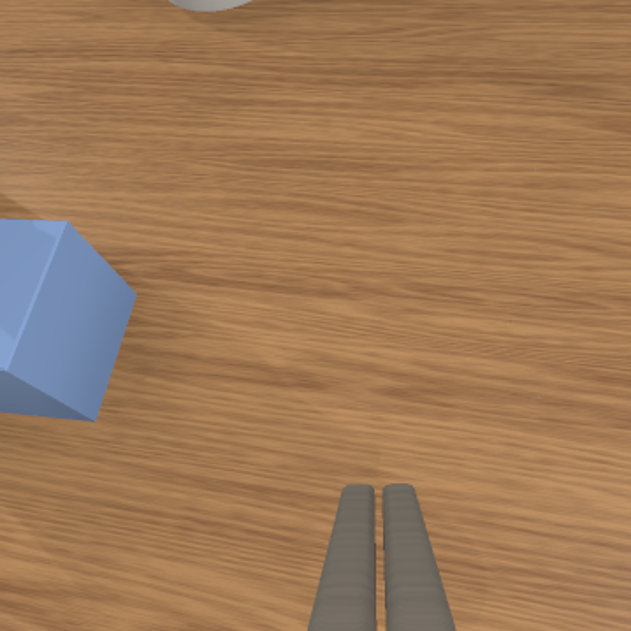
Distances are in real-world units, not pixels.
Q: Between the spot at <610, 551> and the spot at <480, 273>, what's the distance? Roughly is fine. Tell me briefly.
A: Approximately 11 cm.
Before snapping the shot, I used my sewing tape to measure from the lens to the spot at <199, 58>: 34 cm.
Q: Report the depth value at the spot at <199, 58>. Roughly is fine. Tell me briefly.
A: 34 cm, going by the figure you gave.
